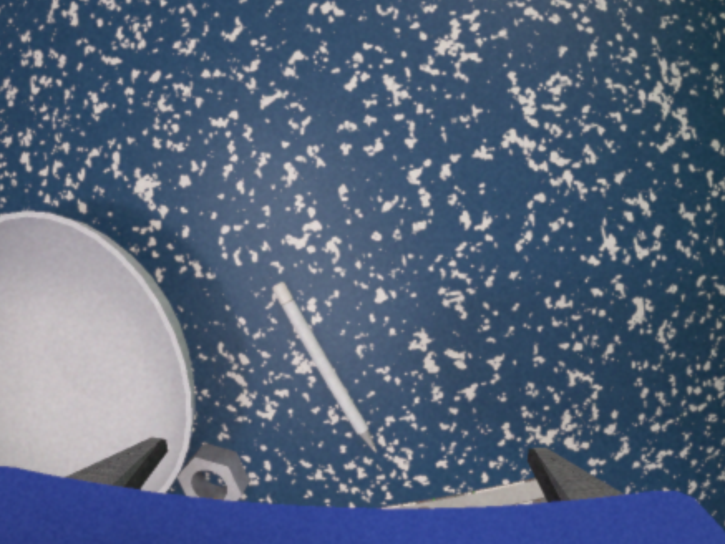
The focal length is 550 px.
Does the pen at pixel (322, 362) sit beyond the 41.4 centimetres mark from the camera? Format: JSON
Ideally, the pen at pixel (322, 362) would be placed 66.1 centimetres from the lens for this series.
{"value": false}
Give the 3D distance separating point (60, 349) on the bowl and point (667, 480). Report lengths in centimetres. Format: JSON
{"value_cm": 43.1}
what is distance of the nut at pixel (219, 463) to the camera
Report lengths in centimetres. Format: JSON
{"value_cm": 32.6}
